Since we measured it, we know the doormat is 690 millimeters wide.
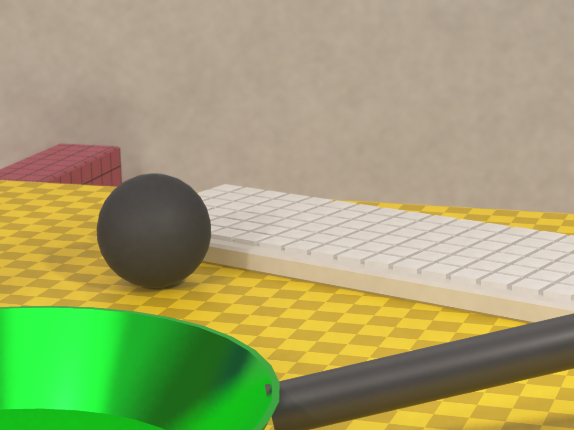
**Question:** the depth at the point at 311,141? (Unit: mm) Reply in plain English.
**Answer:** The point at 311,141 has a depth from the camera of 3032mm.

